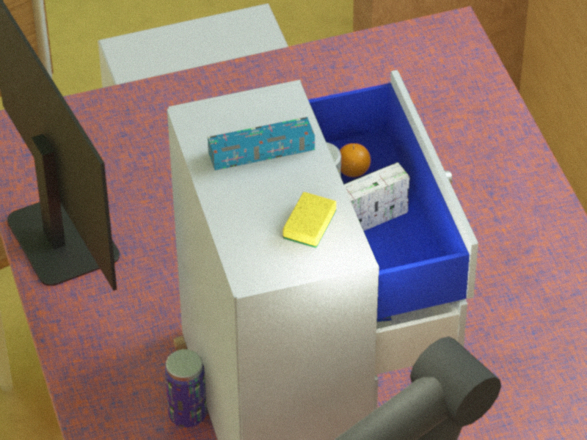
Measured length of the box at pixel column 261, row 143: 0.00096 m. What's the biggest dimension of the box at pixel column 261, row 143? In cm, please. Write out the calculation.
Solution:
0.00096 m can't be right, so I'll go by the picture.
Depth: about 370.7 cm
Opposite edges: (209, 154), (313, 132)
Size in pixels = sqrt((313 - 209)^2 + (154 - 132)^2) = 106 px
Focal length: about 2200 px
True size = depth * size in pixels / focal length = 370.7 * 106 / 2200 = 17.9 cm
